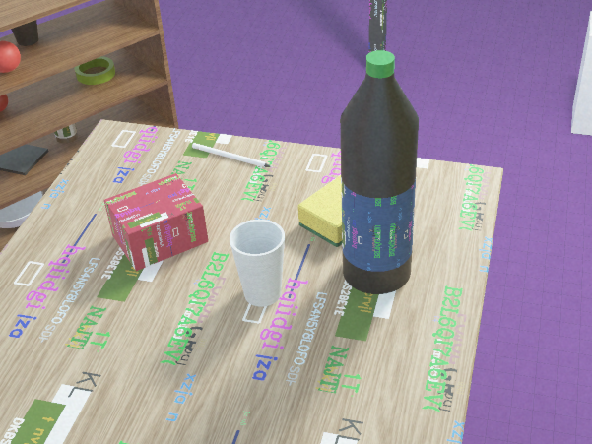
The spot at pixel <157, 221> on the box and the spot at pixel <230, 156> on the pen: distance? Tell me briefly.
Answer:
It comes to 23.4 centimetres.
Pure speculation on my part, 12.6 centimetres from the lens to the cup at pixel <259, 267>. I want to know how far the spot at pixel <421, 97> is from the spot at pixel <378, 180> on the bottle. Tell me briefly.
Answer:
Roughly 198.5 centimetres in a straight line.
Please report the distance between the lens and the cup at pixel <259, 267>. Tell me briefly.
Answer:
Looks like 105.4 centimetres.
